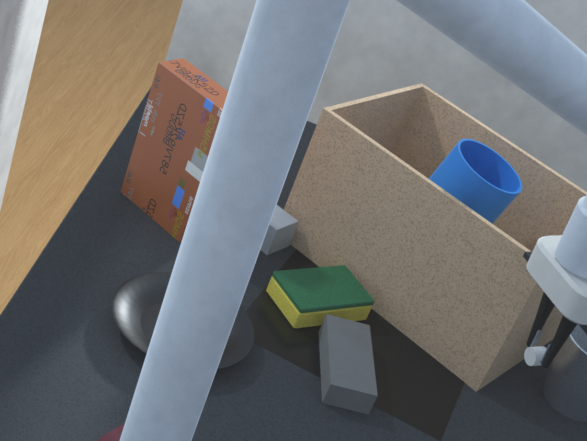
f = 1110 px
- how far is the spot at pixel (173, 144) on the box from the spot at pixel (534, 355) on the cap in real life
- 43.5 cm.
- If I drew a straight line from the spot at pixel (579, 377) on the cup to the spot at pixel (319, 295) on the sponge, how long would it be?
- 28.3 cm.
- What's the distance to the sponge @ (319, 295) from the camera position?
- 117 cm.
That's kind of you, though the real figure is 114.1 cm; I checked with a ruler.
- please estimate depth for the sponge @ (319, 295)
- 114.1 cm.
